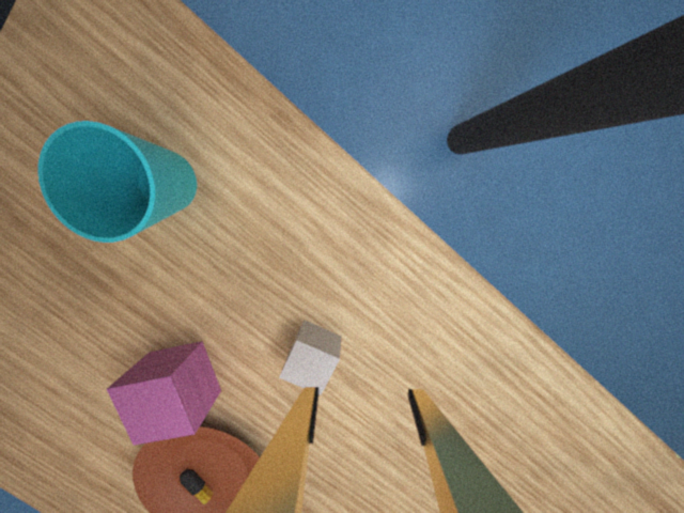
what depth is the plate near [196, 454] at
about 0.337 m

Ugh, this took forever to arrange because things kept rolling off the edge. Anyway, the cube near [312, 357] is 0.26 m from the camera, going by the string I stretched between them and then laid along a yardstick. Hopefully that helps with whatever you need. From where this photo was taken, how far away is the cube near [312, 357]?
0.26 m

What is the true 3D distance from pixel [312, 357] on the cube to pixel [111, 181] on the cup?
about 0.203 m

